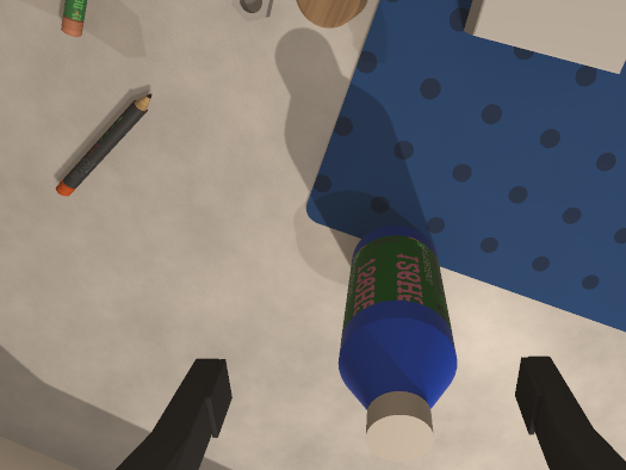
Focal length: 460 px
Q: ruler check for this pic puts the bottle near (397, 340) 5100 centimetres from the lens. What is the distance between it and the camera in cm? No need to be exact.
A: 5100 centimetres can't be right. It looks like about 22 centimetres.
